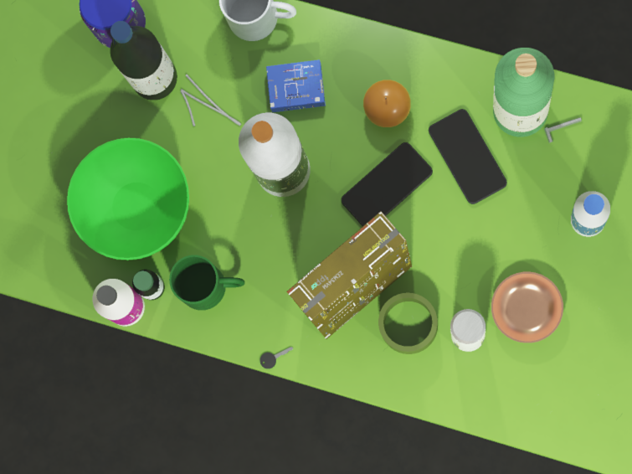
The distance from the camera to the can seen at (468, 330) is 9.3 ft.
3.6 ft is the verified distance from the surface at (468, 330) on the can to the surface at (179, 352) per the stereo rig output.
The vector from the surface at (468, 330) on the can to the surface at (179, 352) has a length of 3.6 ft.
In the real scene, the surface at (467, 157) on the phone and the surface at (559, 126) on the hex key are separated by 0.5 ft, point to point.
